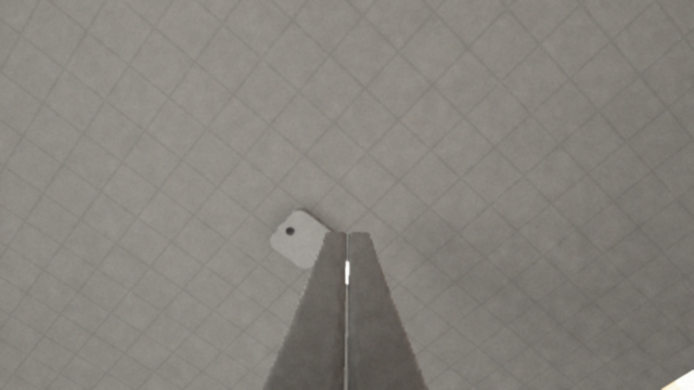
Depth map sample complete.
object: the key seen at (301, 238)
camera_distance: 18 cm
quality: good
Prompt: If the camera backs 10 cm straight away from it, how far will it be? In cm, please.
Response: 28 cm.

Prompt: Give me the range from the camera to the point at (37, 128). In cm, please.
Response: 16.8 cm.

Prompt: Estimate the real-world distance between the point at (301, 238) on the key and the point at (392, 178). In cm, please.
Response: 4.6 cm.

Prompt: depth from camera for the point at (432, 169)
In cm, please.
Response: 17 cm.

